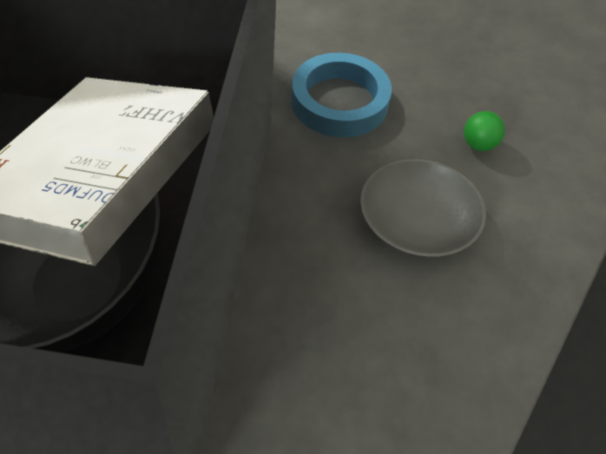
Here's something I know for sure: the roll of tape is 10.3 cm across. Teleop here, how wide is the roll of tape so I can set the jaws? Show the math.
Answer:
Physical span ≈ 10.3 cm (as stated)
So the width is 10.3 cm.
